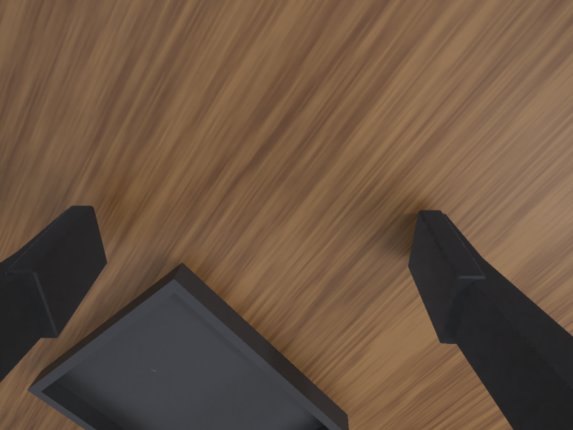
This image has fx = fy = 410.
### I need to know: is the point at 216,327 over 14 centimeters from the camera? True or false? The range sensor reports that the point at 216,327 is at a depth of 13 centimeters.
false

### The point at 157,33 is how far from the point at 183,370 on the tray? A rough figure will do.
11 centimeters

